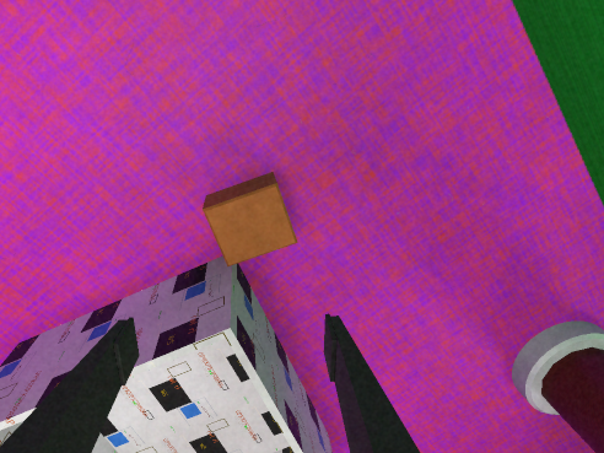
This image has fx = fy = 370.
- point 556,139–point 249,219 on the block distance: 223 mm
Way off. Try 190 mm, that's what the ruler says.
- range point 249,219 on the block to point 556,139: 190 mm
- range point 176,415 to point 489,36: 314 mm
